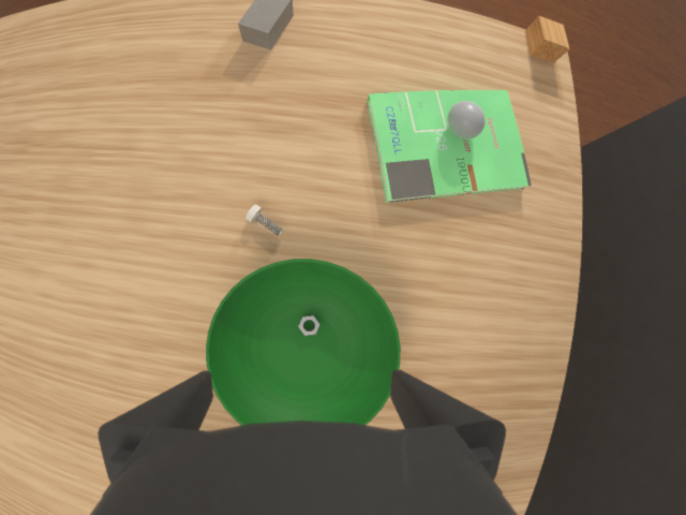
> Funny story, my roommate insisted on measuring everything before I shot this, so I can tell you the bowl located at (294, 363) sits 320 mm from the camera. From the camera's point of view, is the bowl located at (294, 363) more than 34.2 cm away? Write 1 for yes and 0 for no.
0
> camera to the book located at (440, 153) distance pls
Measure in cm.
around 32.8 cm
